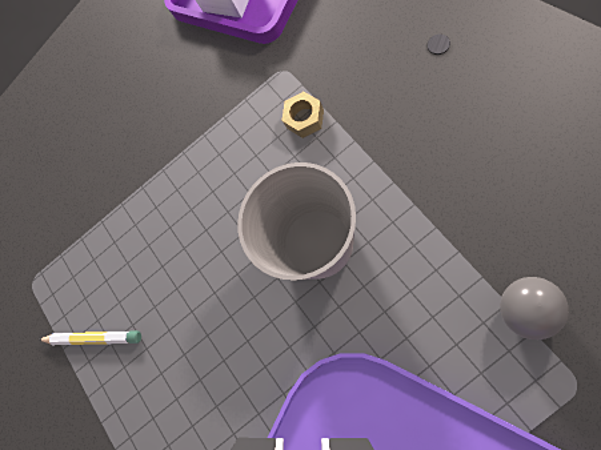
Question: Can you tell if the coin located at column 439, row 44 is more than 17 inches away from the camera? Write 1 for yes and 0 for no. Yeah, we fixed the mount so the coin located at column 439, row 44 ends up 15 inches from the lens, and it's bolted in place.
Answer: 0.

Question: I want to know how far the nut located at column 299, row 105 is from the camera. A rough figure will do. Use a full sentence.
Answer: The camera sees the nut located at column 299, row 105 at a depth of 15 inches.

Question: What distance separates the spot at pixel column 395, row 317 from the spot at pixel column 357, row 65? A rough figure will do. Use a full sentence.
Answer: The vector from the spot at pixel column 395, row 317 to the spot at pixel column 357, row 65 has a length of 7 inches.

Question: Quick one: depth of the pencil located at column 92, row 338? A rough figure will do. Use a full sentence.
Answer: Seen from the camera, the pencil located at column 92, row 338 lies at a depth of 15 inches.

